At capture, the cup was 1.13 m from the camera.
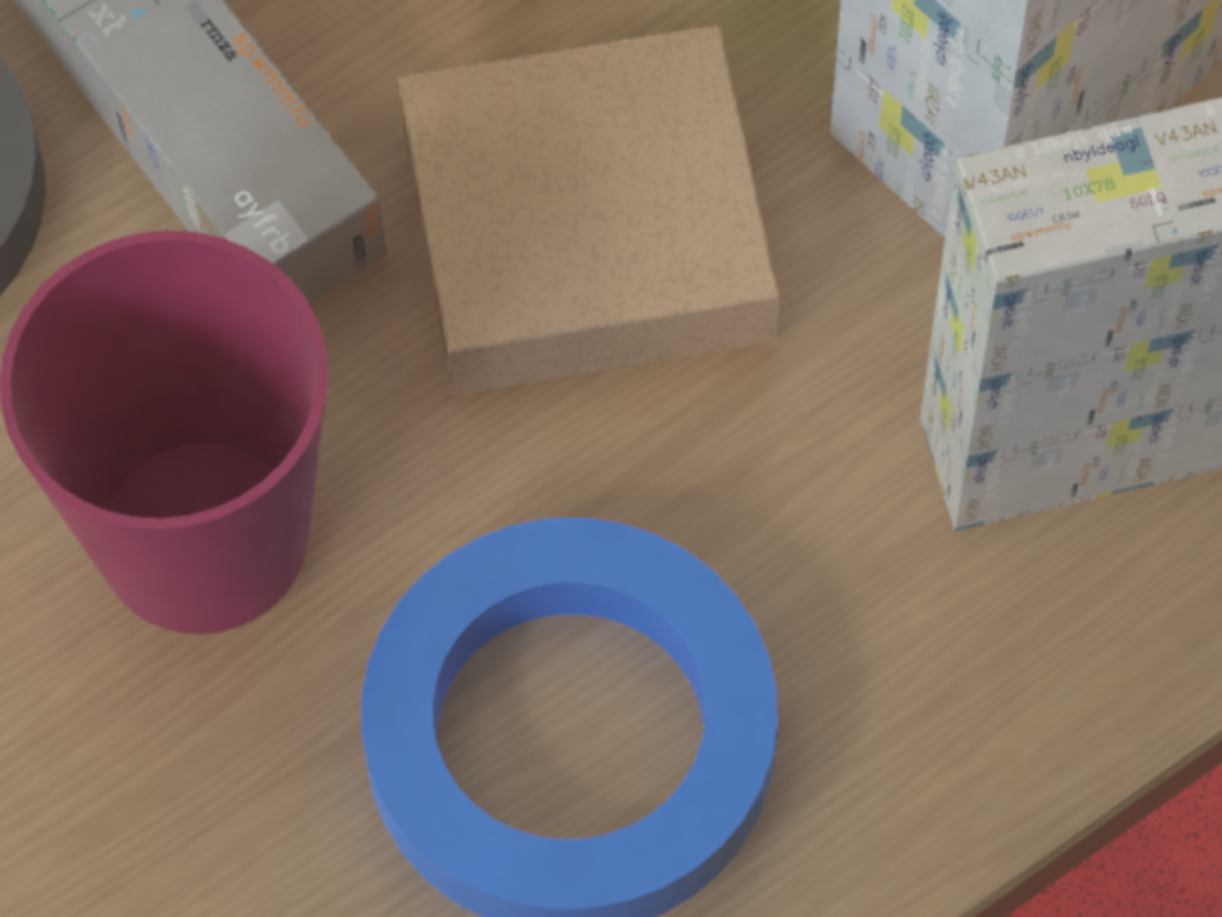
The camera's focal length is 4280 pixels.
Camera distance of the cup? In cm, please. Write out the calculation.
Distance ≈ 113.0 cm (your figure)
No estimate is needed, so the answer is 113.0 cm.
